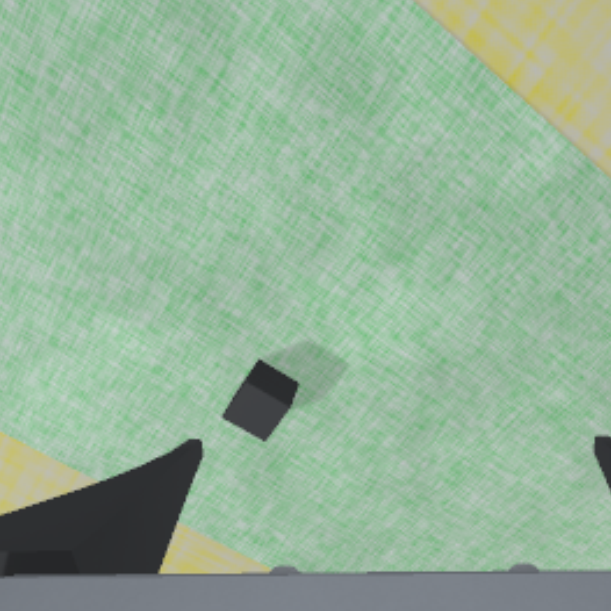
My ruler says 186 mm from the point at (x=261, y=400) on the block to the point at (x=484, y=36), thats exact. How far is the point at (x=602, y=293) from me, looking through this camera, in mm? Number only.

209

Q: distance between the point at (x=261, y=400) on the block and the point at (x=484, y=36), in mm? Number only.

186

